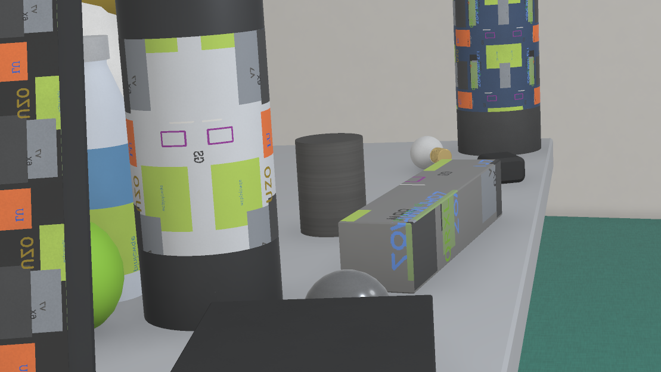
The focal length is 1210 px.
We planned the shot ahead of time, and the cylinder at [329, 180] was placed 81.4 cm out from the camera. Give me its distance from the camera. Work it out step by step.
Distance = 81.4 cm (from the question)
There's nothing to calculate: the depth is 81.4 cm.
